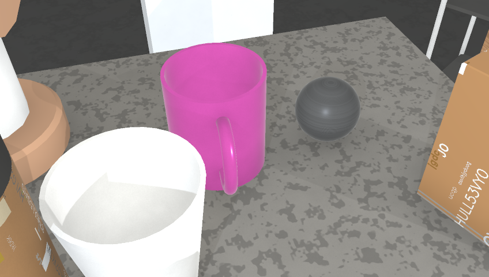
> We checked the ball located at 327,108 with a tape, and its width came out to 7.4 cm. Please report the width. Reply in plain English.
7.4 cm
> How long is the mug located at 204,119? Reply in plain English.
15.9 cm.
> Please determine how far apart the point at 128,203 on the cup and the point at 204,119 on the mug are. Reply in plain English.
It comes to 10.5 cm.
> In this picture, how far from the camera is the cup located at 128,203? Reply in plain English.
The camera is 42.4 cm from the cup located at 128,203.
